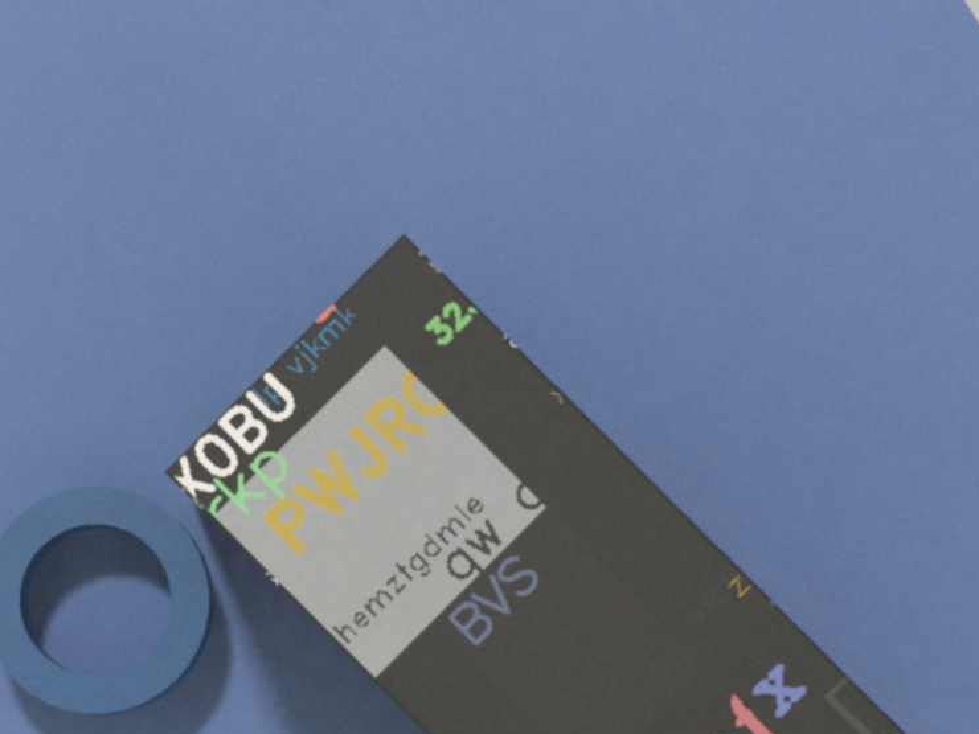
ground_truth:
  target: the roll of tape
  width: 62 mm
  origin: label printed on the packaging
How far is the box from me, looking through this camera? Along the camera's viewing axis, the box is 1276 mm out.
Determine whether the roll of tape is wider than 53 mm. Yes.
